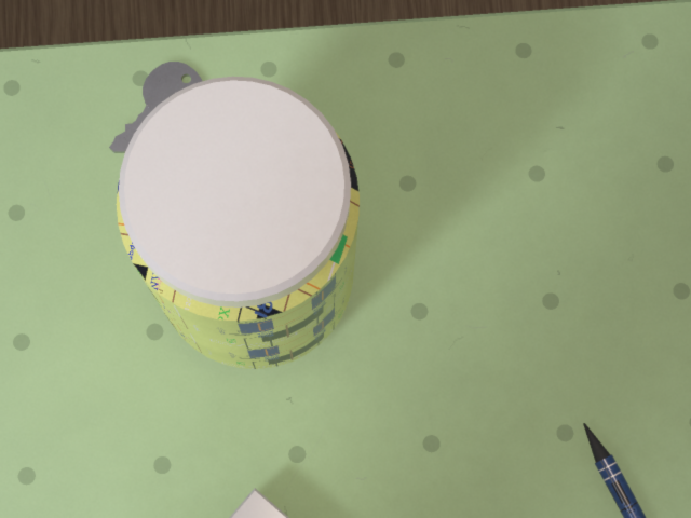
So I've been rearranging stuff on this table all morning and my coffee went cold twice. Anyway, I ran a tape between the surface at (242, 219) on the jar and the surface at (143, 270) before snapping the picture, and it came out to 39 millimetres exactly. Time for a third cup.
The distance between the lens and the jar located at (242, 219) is 463 millimetres.
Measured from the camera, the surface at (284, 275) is 460 millimetres away.
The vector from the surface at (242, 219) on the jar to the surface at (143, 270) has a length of 39 millimetres.
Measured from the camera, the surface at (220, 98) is 471 millimetres away.
